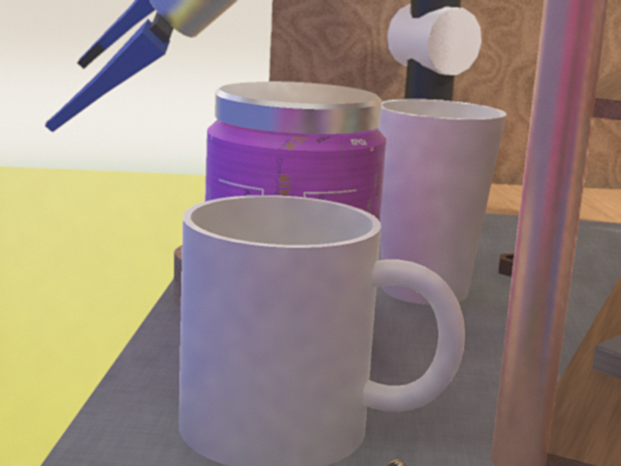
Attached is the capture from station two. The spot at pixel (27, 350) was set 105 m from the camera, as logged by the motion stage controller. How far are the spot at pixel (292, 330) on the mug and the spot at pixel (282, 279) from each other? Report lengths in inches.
roughly 0.8 inches
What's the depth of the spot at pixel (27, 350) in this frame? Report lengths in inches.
That 105 m doesn't fit this picture. I'd estimate 105 inches.
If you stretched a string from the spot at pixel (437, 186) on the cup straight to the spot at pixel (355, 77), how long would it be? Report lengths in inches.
~14.2 inches
